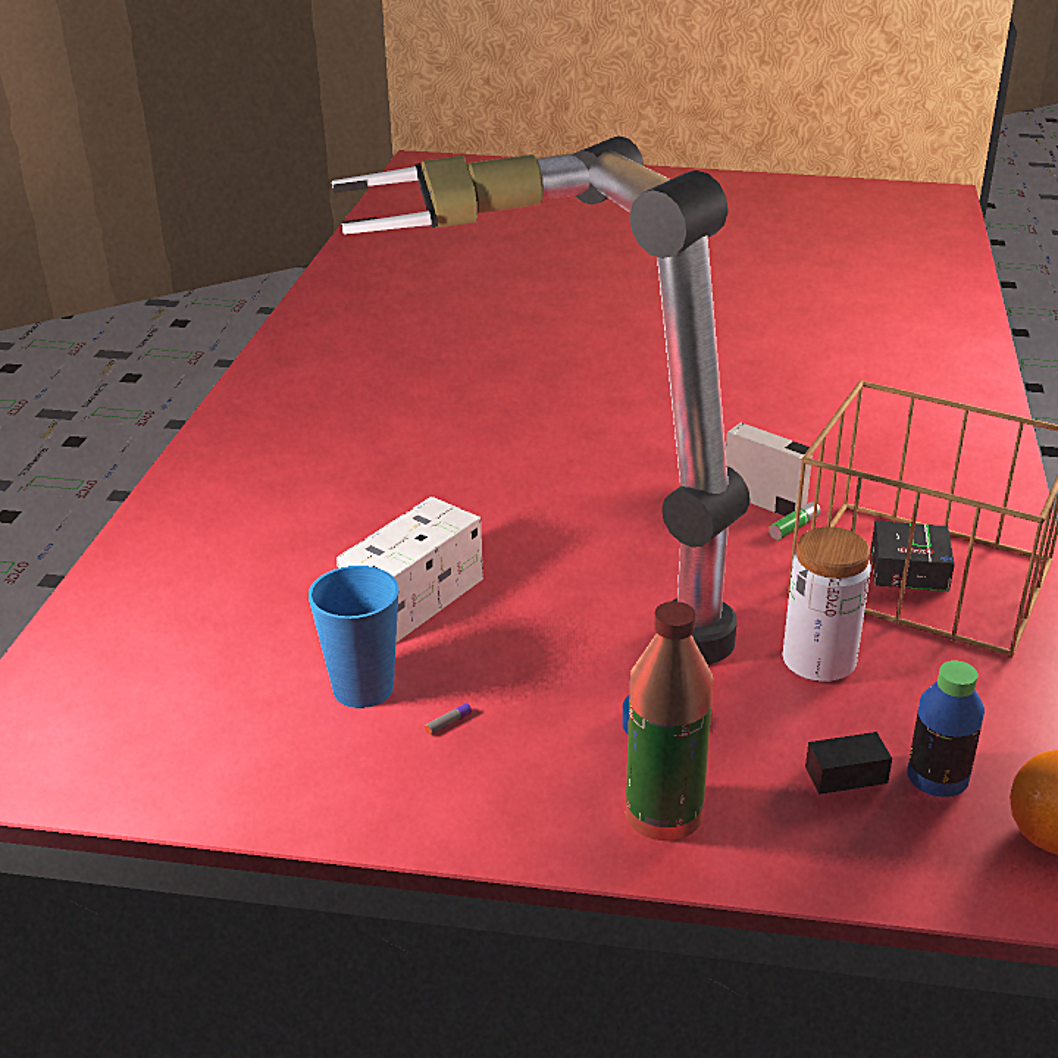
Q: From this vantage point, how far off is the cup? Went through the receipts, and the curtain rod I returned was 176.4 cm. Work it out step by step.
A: Real span ≈ 12.5 cm
Edges: (353, 566), (353, 707)
Span in the image = 707 - 566 = 141 px
Focal length ≈ 1410 px
Depth = focal length × real span / span in the image = 1410 × 12.5 / 141 = 125.0 cm
